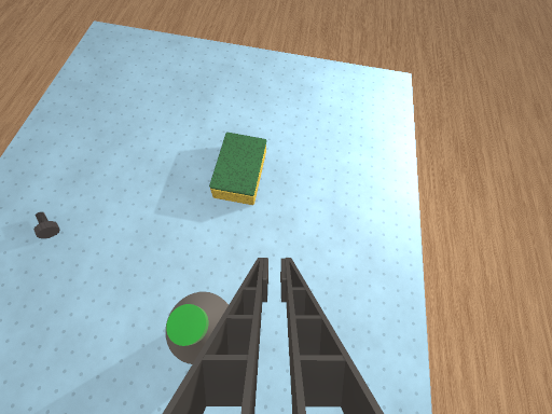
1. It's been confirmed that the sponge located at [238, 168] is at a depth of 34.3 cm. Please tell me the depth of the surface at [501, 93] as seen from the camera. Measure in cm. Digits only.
135.2
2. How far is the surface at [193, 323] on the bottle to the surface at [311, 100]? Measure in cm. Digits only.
37.2
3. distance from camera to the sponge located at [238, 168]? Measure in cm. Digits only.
34.3
